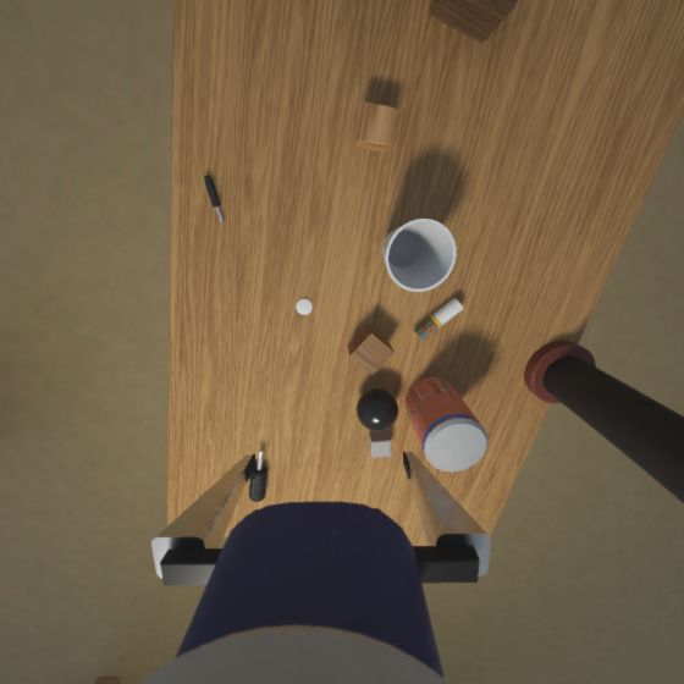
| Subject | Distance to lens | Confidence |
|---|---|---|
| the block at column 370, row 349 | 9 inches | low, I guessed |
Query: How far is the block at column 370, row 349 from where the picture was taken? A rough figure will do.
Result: 16 inches.
